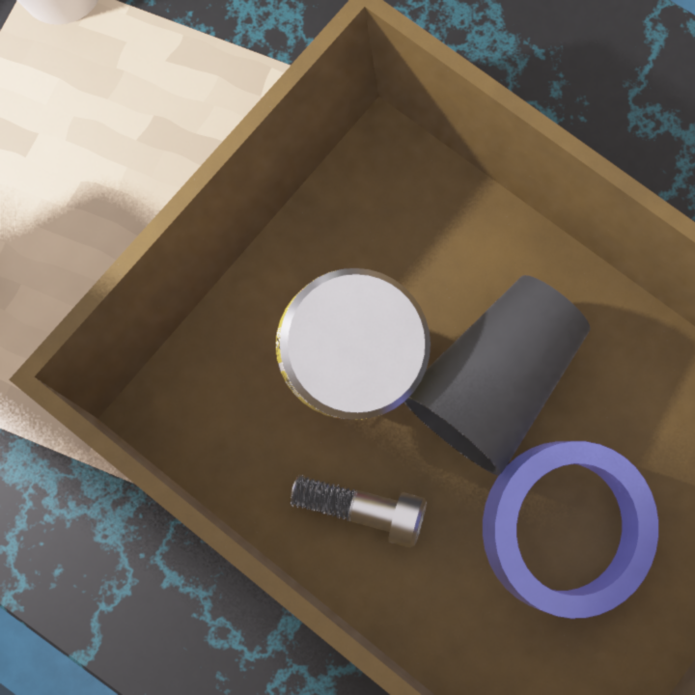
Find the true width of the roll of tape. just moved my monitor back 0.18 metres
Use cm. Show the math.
Distance from the camera ~ 71.7 cm
Endpoints: (483, 529), (657, 529)
Span in pixels = 657 - 483 = 174 px
Focal length ~ 1230 px
Physical span = distance from the camera * span in pixels / focal length = 71.7 * 174 / 1230 = 10.1 cm
